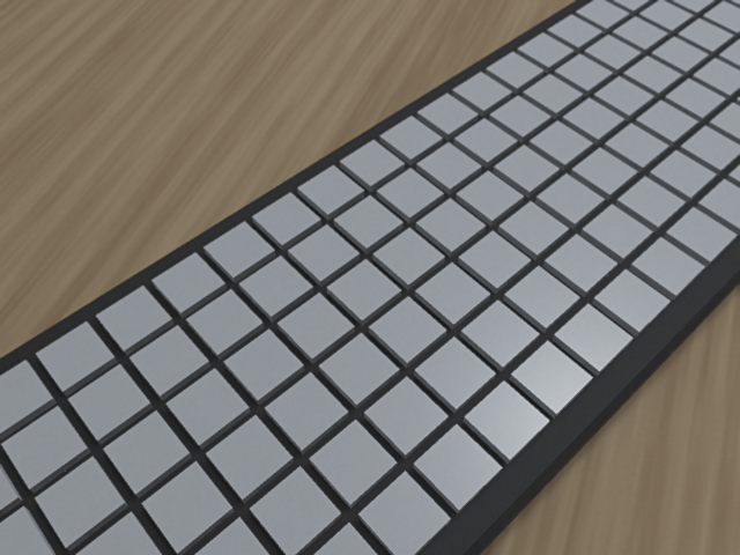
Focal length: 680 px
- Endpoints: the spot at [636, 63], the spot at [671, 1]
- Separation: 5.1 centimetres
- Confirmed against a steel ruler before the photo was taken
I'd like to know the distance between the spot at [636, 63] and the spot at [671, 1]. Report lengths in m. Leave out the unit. 0.051
